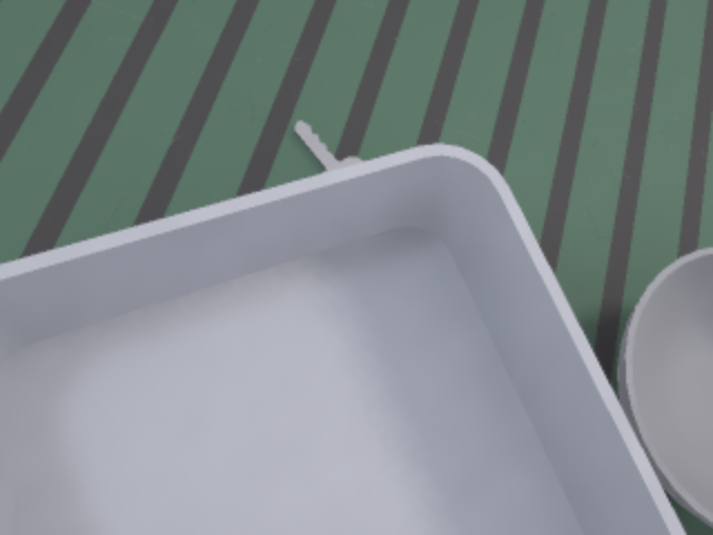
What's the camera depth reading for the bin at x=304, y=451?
roughly 30.5 centimeters
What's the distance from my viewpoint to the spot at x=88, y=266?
roughly 26.2 centimeters
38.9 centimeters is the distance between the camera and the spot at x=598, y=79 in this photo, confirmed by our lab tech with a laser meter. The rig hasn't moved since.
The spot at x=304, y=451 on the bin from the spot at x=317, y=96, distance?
roughly 17 centimeters
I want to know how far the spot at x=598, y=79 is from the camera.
38.9 centimeters
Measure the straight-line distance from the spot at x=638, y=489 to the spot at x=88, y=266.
roughly 20.3 centimeters
